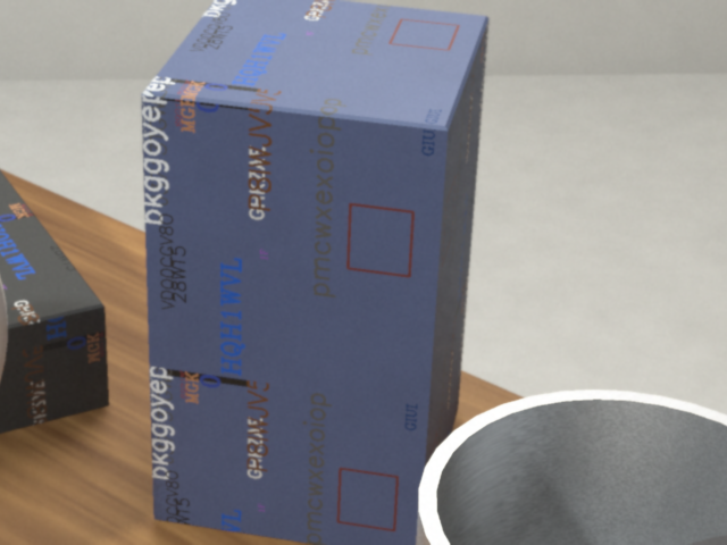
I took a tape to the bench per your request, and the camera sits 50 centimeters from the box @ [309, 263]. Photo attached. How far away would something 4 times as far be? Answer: 200 centimeters
